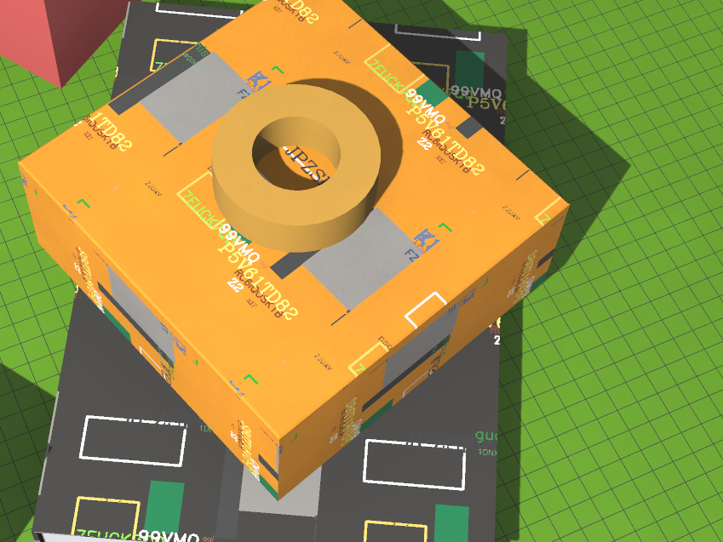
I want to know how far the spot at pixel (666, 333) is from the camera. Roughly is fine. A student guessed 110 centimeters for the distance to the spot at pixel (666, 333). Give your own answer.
Approx. 64 centimeters

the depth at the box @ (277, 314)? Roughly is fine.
Approx. 53 centimeters

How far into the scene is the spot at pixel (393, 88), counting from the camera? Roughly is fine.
Approx. 58 centimeters

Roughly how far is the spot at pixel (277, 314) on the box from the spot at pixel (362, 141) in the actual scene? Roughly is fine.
Approx. 7 centimeters

